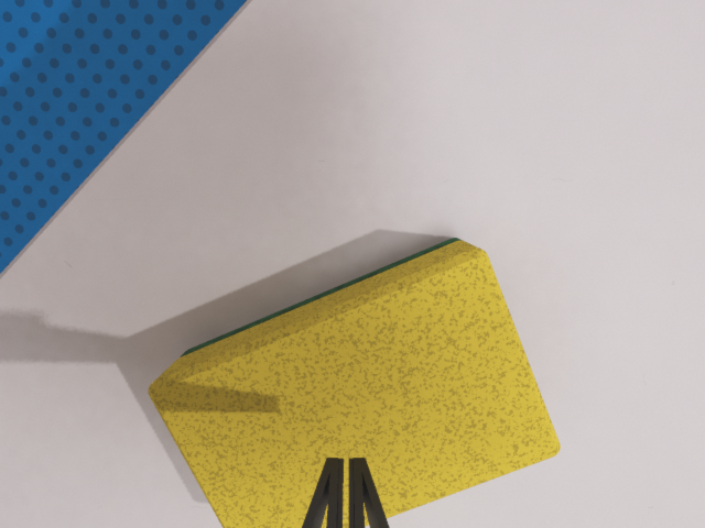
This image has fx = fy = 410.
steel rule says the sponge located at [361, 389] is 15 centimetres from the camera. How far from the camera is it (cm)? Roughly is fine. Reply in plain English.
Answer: The sponge located at [361, 389] sits 15 centimetres from the camera.
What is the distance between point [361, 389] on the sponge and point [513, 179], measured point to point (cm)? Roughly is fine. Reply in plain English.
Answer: The 3D distance between point [361, 389] on the sponge and point [513, 179] comes to 11 centimetres.
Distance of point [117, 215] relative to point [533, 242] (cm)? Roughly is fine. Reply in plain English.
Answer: From point [533, 242] to point [117, 215] it is 18 centimetres.
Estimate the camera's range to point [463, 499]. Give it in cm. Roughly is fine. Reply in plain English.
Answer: In camera coordinates, point [463, 499] has a depth of 20 centimetres.
